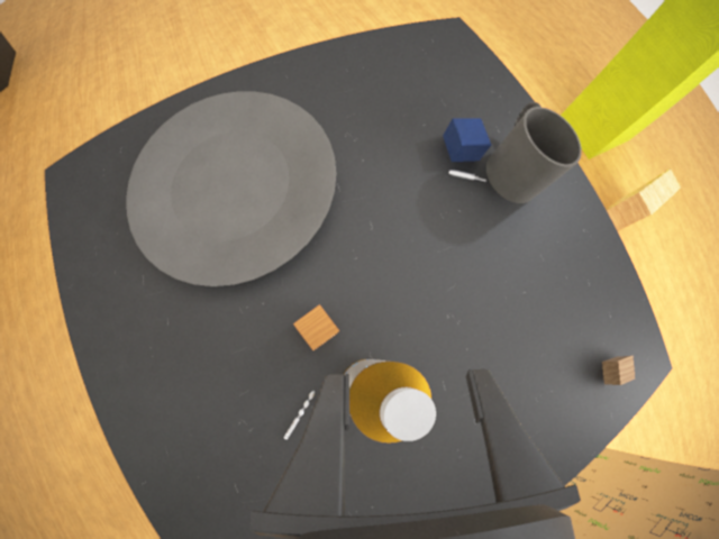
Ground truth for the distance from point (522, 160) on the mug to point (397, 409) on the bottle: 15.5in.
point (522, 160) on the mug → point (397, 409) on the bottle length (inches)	15.5
